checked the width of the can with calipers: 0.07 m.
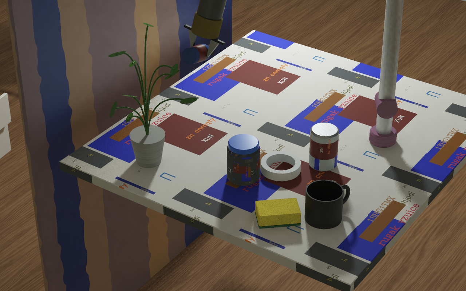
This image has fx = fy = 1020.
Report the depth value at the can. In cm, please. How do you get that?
Real size: about 7.0 cm (given)
Edges: (309, 146), (337, 147)
Size in the image = sqrt((337 - 309)^2 + (147 - 146)^2) = 28 px
Distance from the camera = focal length * real size / size in the image = 1020 * 7.0 / 28 = 255.0 cm
